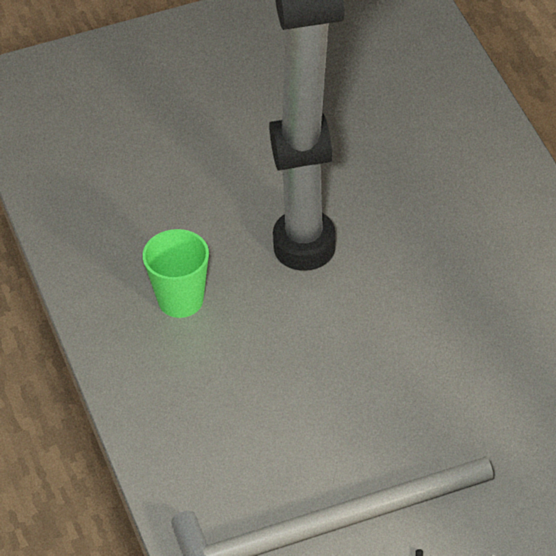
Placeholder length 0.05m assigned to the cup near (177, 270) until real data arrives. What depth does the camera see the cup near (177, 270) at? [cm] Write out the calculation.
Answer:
Real span ≈ 9.9 cm
Edges: (175, 229), (175, 316)
Span in pixels = 316 - 229 = 87 px
Focal length ≈ 2160 px
Distance = focal length × real span / span in pixels = 2160 × 9.9 / 87 = 245.8 cm
